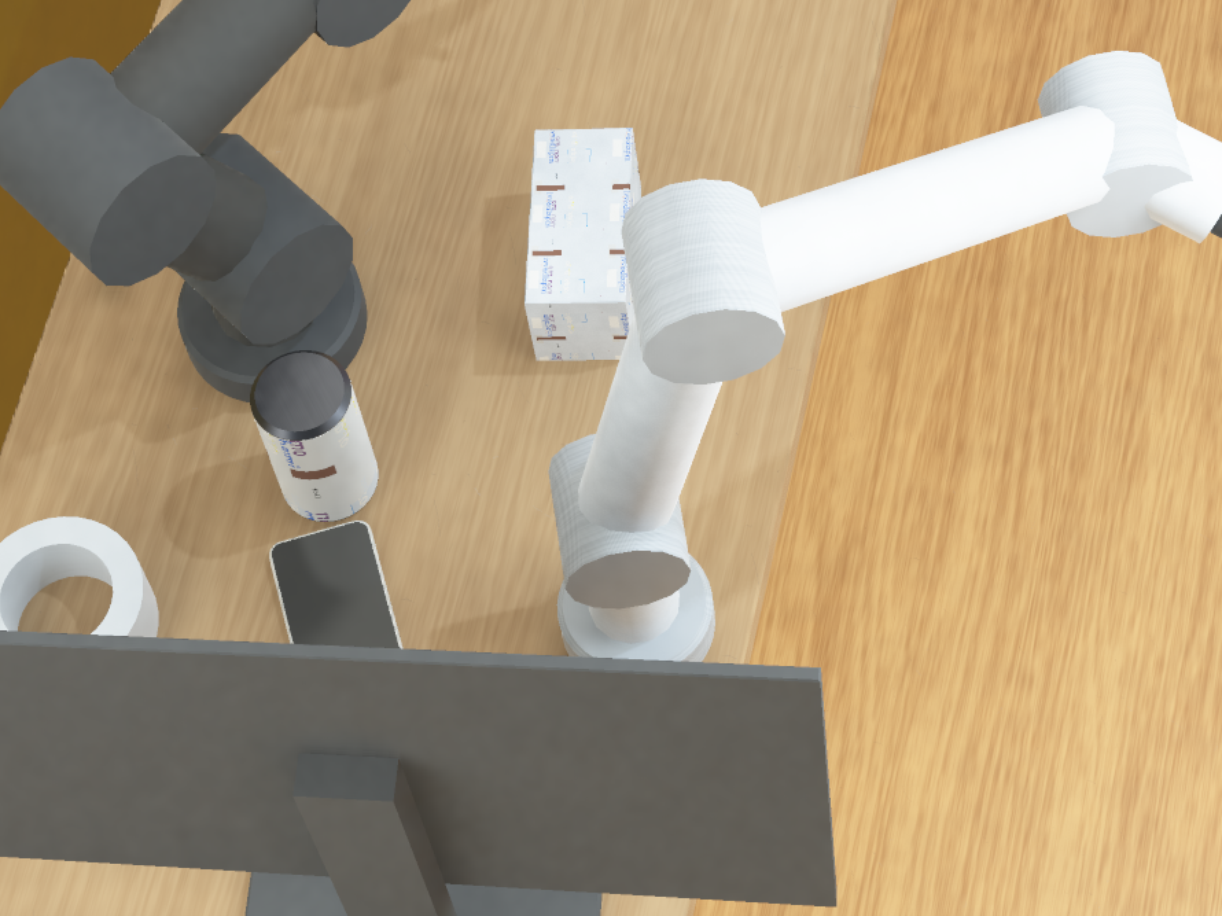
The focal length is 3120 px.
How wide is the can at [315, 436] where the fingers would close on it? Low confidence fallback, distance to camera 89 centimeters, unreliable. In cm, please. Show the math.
Distance: about 199.6 cm
Edges: (268, 451), (362, 420)
Apparent size = sqrt((362 - 268)^2 + (451 - 420)^2) = 99 px
Actual size = distance * apparent size / focal length = 199.6 * 99 / 3120 = 6.3 cm
